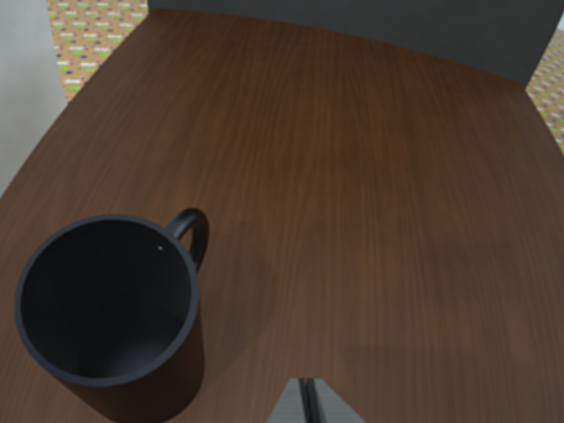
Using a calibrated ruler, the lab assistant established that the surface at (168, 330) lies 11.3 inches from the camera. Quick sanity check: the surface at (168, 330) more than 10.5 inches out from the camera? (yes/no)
yes
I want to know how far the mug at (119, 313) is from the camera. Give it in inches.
Seen from the camera, the mug at (119, 313) lies at a depth of 11.4 inches.
